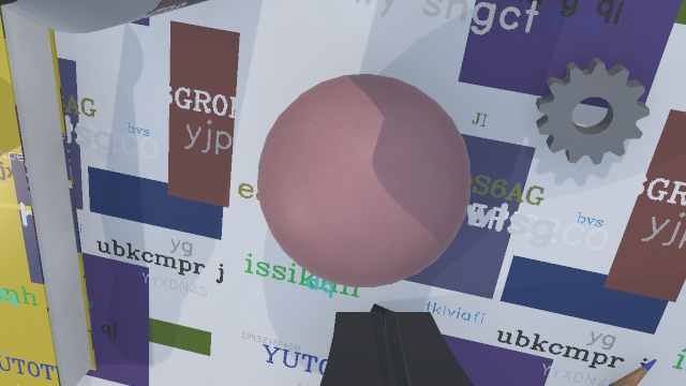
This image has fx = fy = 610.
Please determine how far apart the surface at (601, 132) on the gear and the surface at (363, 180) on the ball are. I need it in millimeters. approx. 89 mm
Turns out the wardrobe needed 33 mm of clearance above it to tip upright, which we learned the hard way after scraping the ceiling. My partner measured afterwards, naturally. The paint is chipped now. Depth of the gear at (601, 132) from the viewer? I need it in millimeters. approx. 199 mm
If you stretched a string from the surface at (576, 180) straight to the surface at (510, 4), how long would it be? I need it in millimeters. approx. 66 mm
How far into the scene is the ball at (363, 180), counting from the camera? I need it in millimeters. approx. 160 mm
